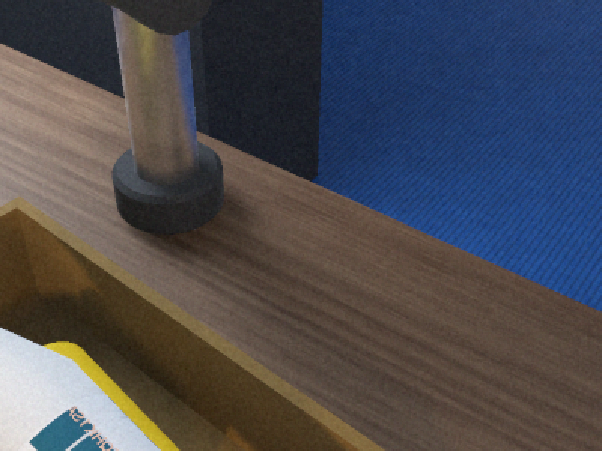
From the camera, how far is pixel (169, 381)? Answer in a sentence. The camera sees pixel (169, 381) at a depth of 0.52 metres.
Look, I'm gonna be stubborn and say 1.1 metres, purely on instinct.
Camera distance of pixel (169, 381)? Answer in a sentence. Pixel (169, 381) sits 0.52 metres from the camera.
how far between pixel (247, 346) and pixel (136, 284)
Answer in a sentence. Measured point to point, pixel (247, 346) and pixel (136, 284) are 0.1 metres apart.
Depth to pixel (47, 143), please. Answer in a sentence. Pixel (47, 143) is at a depth of 0.72 metres.
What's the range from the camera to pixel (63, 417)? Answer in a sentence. Pixel (63, 417) has a depth from the camera of 0.36 metres.
